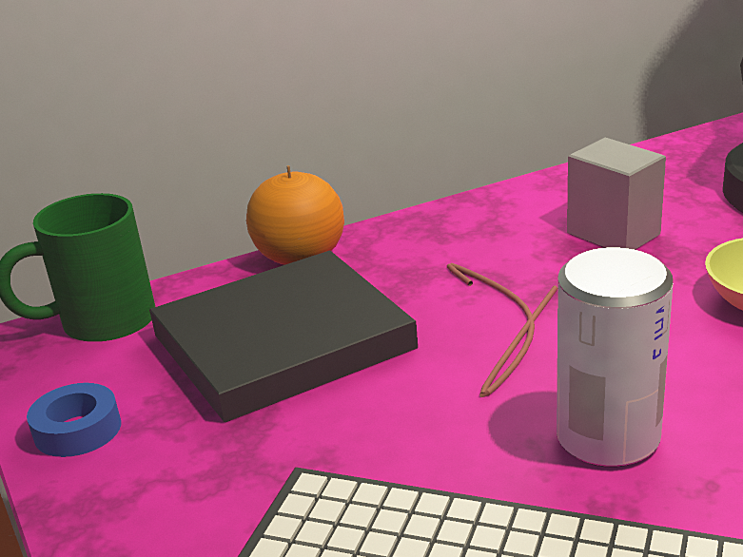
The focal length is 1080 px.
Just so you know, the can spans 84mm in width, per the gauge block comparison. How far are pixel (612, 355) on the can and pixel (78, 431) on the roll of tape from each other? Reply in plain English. It comes to 454mm.
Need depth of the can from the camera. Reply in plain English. That's 816mm.
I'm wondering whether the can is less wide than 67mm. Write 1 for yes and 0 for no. 0
